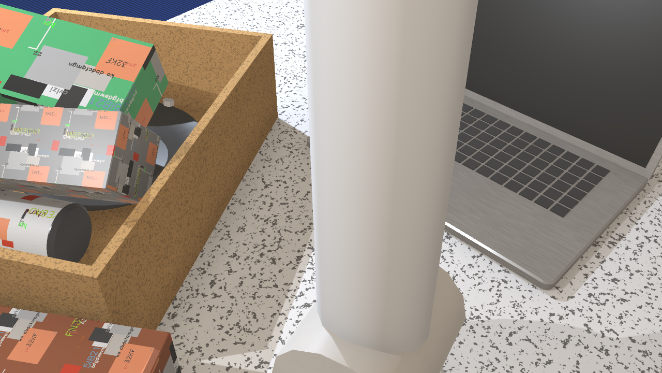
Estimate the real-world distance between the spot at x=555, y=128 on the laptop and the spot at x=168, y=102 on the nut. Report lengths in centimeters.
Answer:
49.2
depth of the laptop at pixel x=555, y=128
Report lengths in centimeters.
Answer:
75.4
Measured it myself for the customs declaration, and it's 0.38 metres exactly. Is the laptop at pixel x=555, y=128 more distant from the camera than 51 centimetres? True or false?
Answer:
False.
